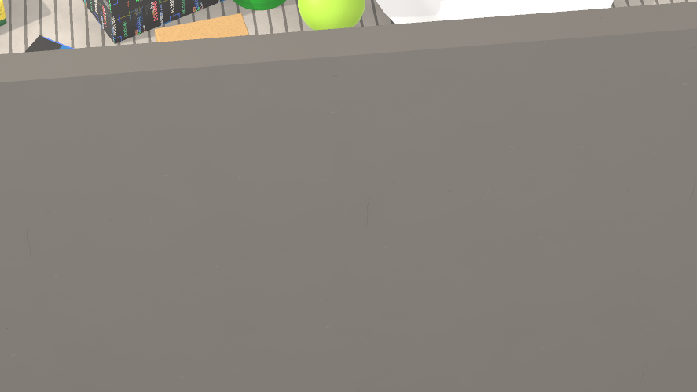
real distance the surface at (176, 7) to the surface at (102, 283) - 69.2cm.
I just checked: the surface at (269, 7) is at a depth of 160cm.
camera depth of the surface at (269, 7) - 160cm.
